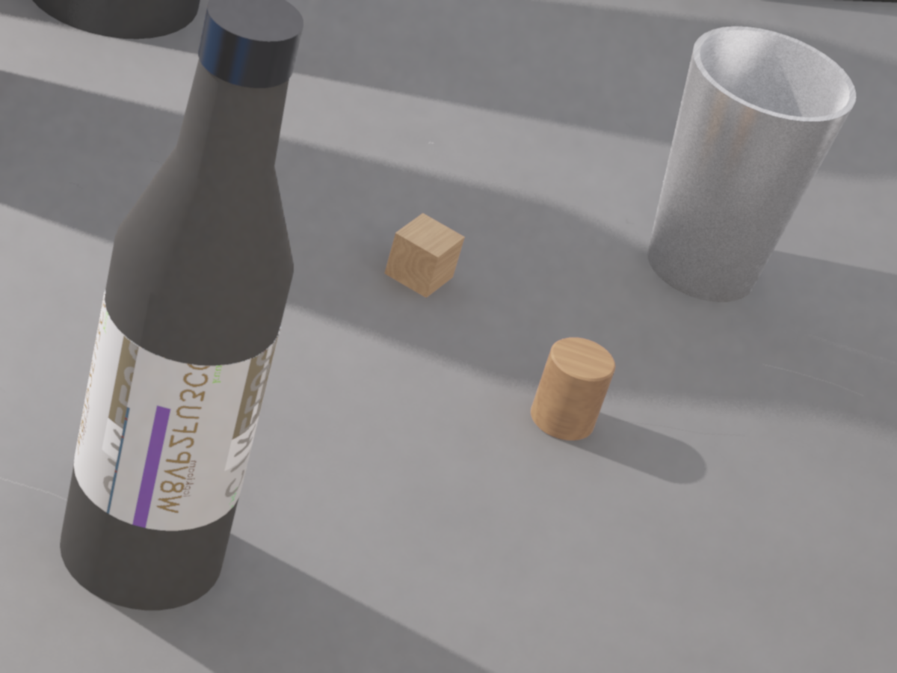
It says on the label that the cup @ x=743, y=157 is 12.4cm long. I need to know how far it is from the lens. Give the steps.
Physical size = 12.4 cm (your figure)
Endpoints: (661, 279), (793, 39)
Size in the image = √((793 − 661)² + (279 − 39)²) = 274 px
Focal length ≈ 2270 px
Depth = focal length × physical size / size in the image = 2270 × 12.4 / 274 = 102.7 cm
